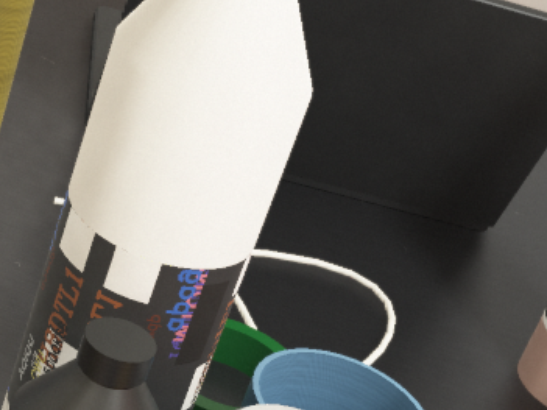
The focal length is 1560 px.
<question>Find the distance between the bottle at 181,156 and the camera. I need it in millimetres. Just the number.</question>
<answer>638</answer>
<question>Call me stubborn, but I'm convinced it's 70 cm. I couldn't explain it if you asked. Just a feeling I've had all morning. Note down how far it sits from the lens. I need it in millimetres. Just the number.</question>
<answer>638</answer>
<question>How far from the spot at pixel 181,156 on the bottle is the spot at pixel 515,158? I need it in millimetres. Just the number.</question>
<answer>511</answer>
